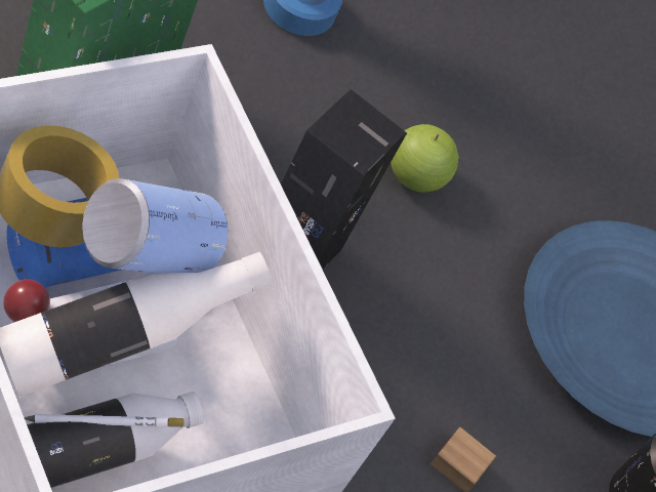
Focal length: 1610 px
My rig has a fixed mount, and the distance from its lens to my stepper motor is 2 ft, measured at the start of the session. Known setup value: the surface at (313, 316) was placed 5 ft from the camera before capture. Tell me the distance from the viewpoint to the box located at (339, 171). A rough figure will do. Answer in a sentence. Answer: Measured from the camera, the box located at (339, 171) is 5 ft away.
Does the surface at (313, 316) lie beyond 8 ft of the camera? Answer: Nope.
